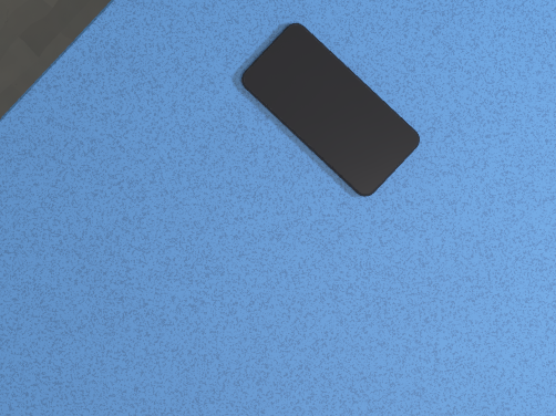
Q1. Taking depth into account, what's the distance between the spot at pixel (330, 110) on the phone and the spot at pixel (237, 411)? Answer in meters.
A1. 0.25

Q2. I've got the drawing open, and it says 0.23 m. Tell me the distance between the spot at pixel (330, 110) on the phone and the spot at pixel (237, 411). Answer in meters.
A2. 0.23

